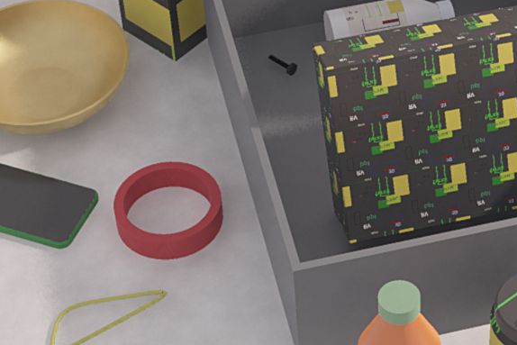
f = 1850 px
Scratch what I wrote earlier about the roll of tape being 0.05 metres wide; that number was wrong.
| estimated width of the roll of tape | 0.09 metres |
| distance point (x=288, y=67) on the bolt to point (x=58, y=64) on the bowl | 0.22 metres |
